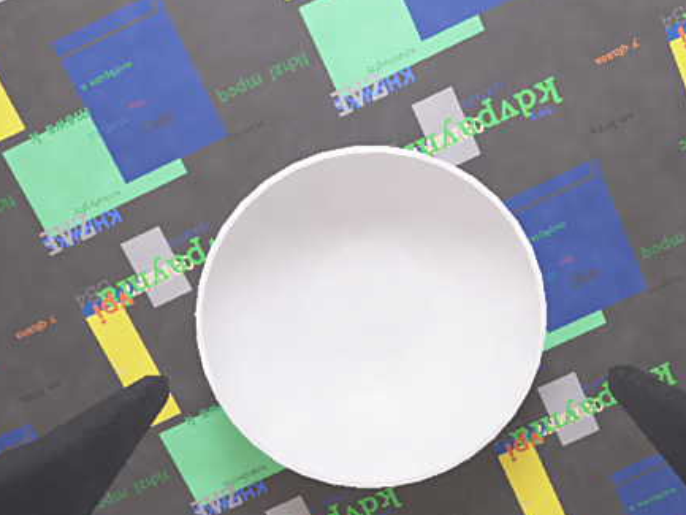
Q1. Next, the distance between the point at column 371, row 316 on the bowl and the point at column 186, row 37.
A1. 20.1 centimetres or so.

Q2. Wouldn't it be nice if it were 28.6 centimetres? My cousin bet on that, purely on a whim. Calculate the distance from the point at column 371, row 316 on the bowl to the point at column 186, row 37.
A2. I get 20.1 centimetres.

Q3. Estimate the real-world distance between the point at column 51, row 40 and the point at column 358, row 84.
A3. That's roughly 18.2 centimetres.

